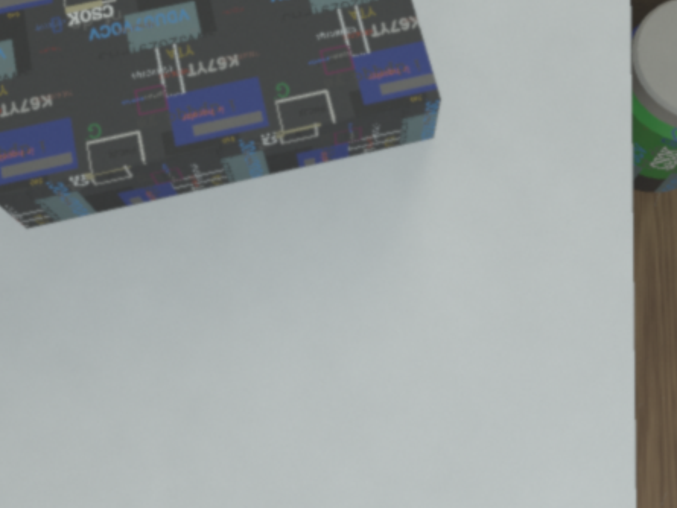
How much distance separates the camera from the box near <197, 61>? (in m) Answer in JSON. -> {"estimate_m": 0.329}
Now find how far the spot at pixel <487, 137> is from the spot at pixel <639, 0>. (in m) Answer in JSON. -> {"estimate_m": 0.184}
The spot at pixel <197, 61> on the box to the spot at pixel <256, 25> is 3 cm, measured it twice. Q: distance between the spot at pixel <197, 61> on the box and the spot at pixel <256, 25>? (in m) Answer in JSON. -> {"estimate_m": 0.03}
